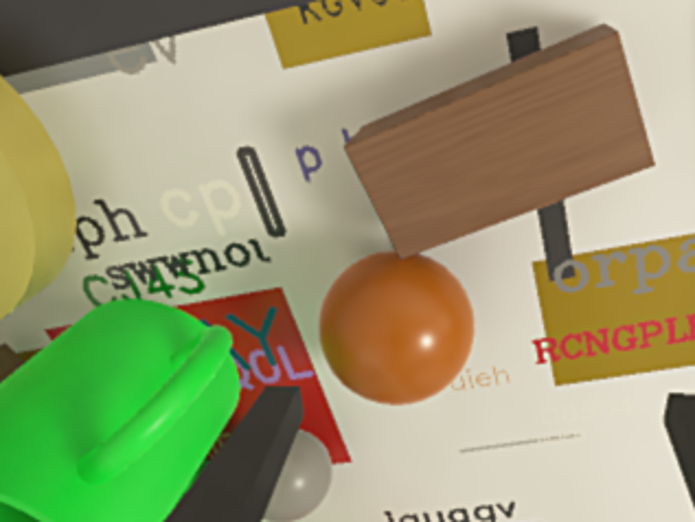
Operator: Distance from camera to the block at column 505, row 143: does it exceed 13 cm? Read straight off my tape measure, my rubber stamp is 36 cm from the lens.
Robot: Yes.
